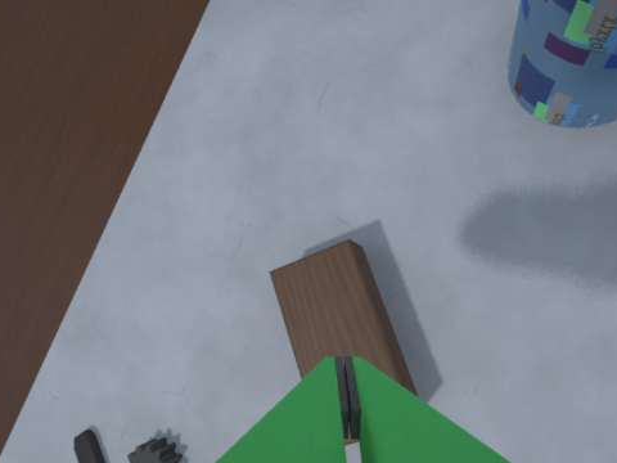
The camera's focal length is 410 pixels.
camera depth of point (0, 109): 173.2 centimeters
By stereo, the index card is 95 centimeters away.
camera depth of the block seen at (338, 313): 21.6 centimeters
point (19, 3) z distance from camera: 180.6 centimeters
